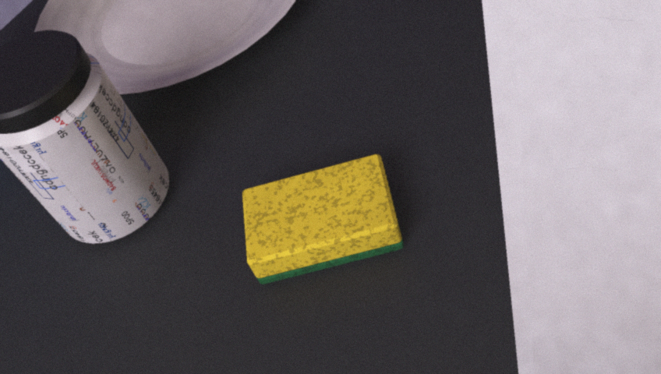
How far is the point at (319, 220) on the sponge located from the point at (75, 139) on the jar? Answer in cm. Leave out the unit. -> 14.5
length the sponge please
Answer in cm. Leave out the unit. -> 8.8
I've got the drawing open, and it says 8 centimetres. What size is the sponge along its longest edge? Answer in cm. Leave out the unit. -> 8
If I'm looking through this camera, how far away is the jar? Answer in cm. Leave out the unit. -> 37.2
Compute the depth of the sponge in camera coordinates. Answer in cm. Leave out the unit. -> 37.9
